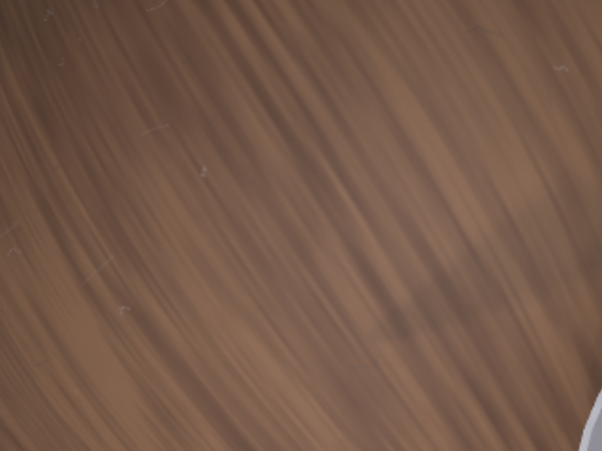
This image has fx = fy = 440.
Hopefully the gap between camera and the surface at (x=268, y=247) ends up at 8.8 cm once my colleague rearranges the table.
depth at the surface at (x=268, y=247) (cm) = 14.6
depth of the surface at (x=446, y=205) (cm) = 12.9
